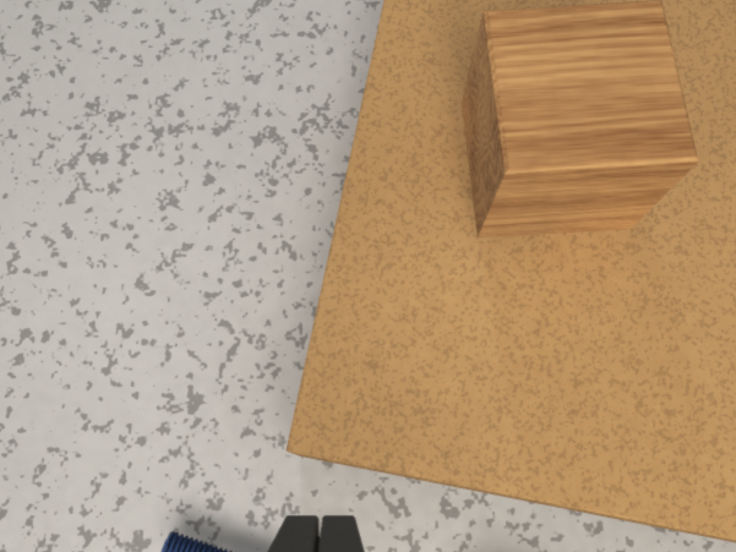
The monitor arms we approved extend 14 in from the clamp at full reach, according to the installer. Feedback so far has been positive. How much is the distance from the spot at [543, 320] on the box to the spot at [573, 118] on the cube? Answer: Straight line: 2.9 in.
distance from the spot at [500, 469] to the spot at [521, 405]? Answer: Roughly 0.9 in.
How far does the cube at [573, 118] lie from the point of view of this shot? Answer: About 7.7 in from the camera.
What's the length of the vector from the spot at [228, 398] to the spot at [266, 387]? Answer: Around 0.6 in.
